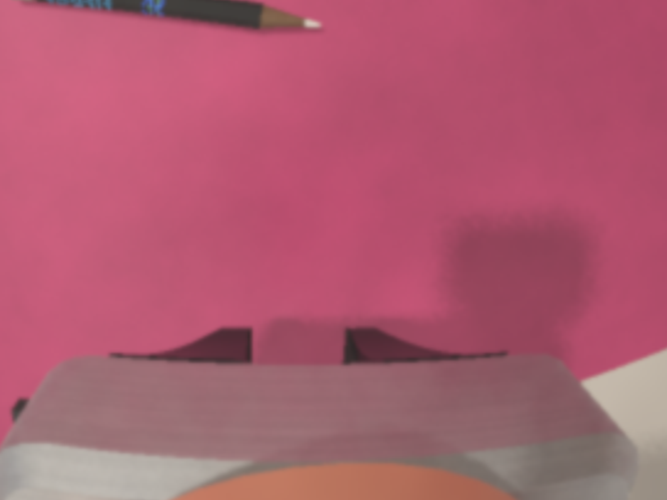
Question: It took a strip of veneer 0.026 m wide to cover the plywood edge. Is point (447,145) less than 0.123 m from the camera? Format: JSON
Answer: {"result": false}

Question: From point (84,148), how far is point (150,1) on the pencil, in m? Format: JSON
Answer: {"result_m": 0.05}

